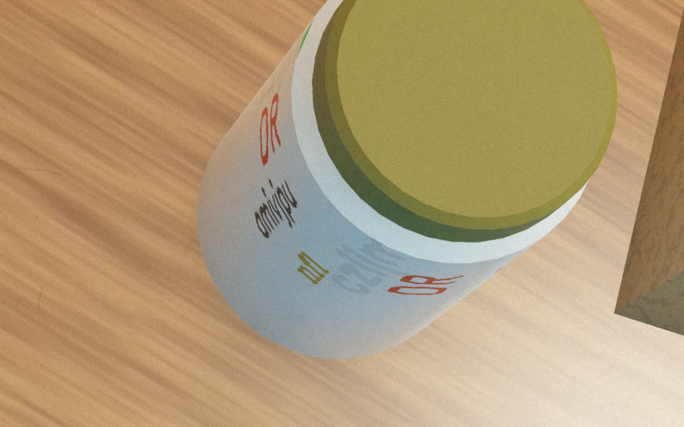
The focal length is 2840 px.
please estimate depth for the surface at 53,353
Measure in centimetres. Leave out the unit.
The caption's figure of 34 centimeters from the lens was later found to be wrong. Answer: 66.4
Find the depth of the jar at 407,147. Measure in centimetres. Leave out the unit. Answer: 56.1
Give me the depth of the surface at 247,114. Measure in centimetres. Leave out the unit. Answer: 63.2
